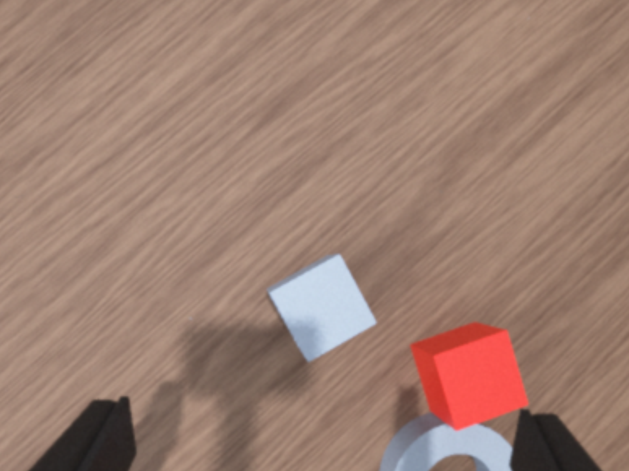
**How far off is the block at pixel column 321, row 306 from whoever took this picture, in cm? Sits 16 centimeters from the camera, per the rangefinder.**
16

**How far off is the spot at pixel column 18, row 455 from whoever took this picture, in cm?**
16.9

